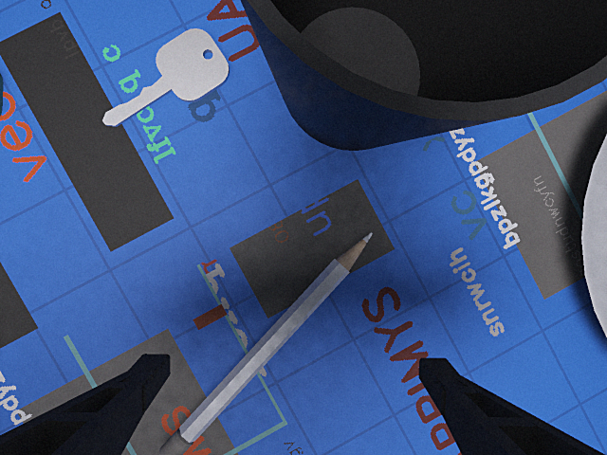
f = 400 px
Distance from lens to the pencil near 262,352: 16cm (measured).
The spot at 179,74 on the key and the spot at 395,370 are 15.1cm apart.
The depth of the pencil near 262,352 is 16cm.
